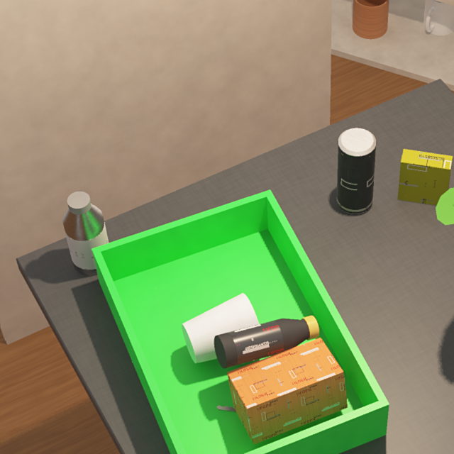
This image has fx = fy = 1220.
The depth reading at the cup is 1.57 m.
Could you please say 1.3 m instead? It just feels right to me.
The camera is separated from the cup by 1.57 m.
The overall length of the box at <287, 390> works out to 0.14 m.
